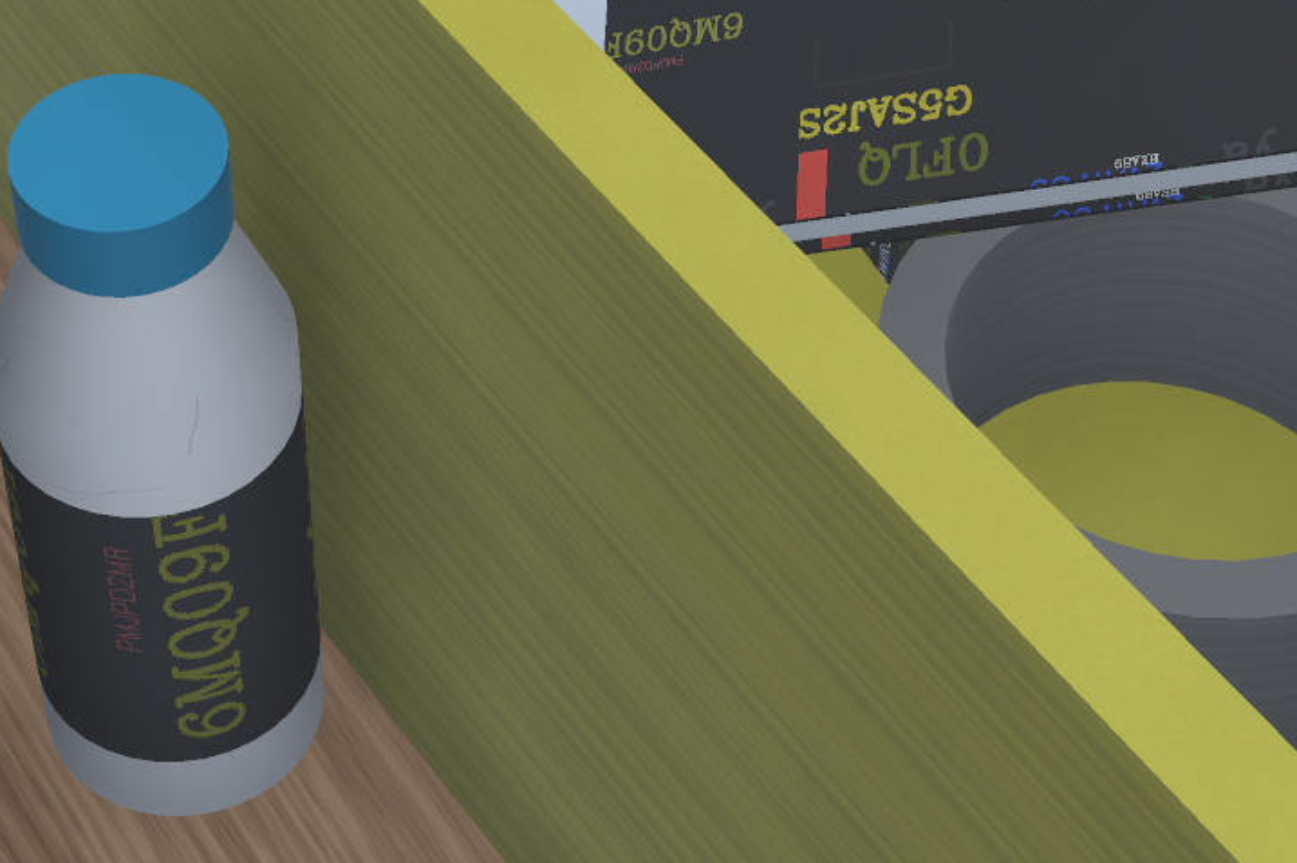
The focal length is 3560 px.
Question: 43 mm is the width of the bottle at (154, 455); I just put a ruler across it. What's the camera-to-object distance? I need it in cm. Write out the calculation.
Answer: Physical size = 4.3 cm (given)
Edge pixels: (1, 458), (303, 431)
Size in pixels = sqrt((303 - 1)**2 + (458 - 431)**2) = 303 px
Distance = focal length * physical size / size in pixels = 3560 * 4.3 / 303 = 50.5 cm
